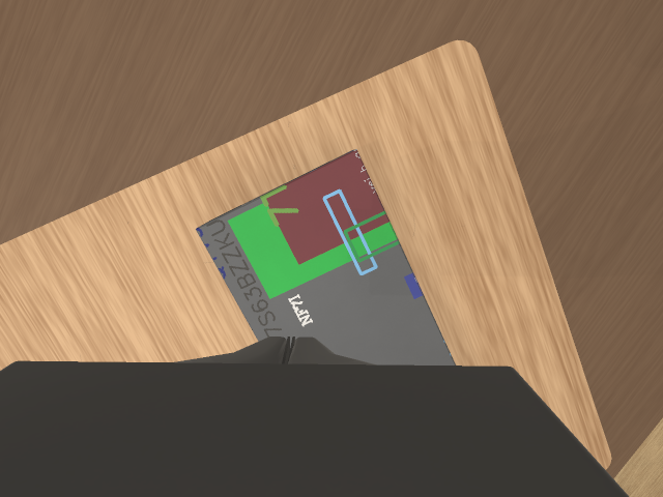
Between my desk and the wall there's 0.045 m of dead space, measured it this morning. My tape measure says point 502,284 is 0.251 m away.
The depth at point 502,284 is 0.251 m.
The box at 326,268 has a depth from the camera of 0.212 m.
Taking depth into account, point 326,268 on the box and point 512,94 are 0.136 m apart.
